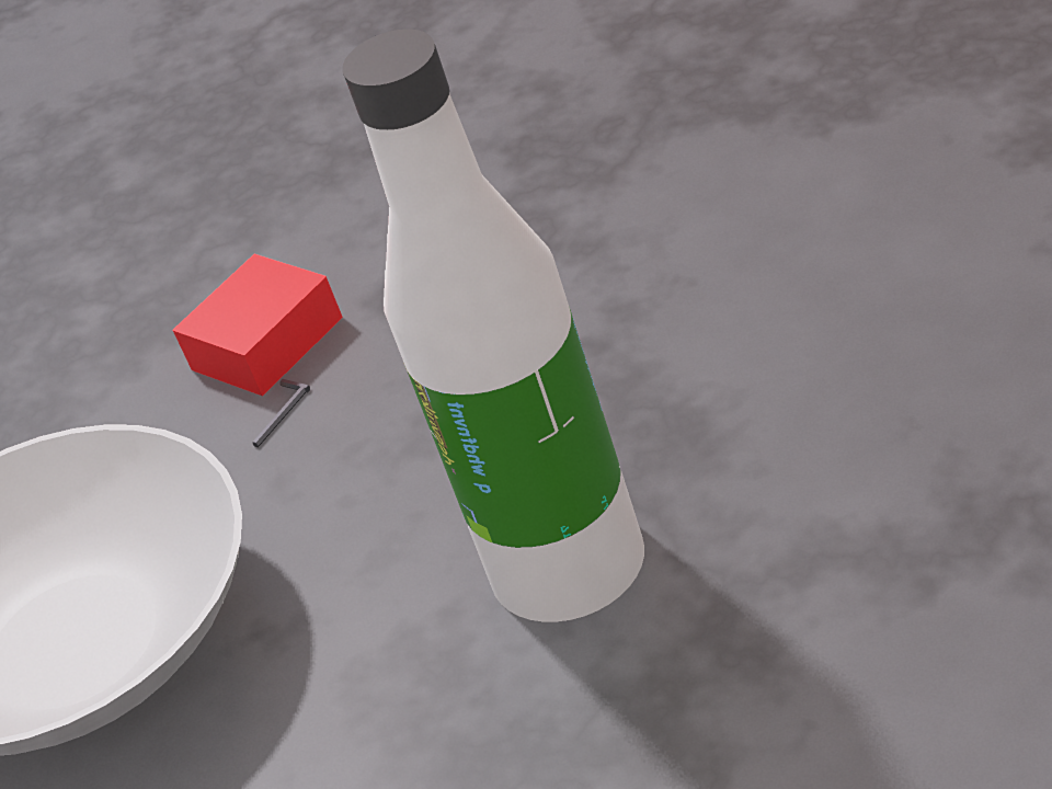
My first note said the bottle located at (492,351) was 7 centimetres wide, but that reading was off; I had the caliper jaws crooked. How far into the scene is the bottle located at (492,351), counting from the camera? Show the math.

Real size ≈ 5.9 cm
Edge pixels: (401, 356), (564, 293)
Size in pixels = √((564 - 401)² + (356 - 293)²) = 175 px
Focal length ≈ 2230 px
Distance from the camera = focal length · real size / size in pixels = 2230 · 5.9 / 175 = 75.2 cm
